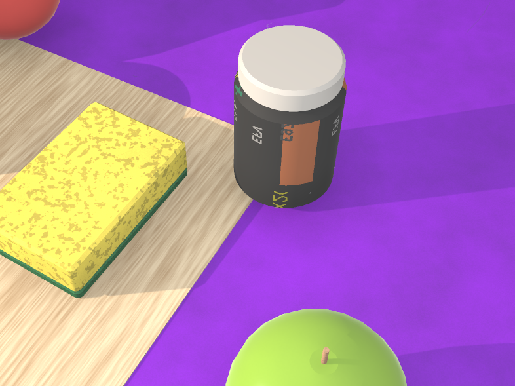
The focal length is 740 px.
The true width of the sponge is 3 inches.
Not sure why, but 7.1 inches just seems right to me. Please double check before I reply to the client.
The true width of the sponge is 3 inches.
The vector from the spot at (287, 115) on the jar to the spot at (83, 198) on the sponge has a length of 5 inches.
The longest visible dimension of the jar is 4.2 inches.
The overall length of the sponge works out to 4.4 inches.
